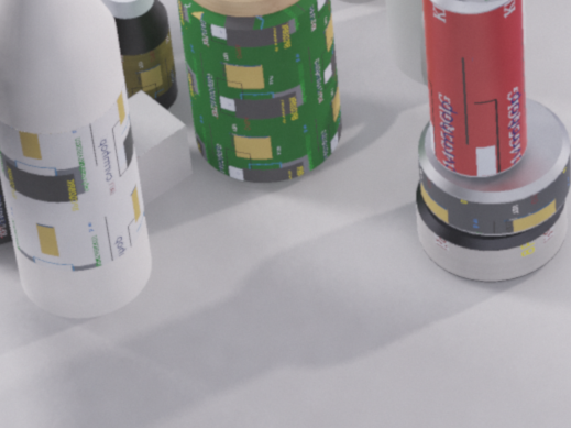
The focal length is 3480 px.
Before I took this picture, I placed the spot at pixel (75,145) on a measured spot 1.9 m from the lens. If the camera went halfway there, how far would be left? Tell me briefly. Going by the figure you gave, it's 0.95 m.
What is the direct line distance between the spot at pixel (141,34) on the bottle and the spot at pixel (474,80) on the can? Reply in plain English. Straight-line distance, the spot at pixel (141,34) on the bottle to the spot at pixel (474,80) on the can: 0.25 m.
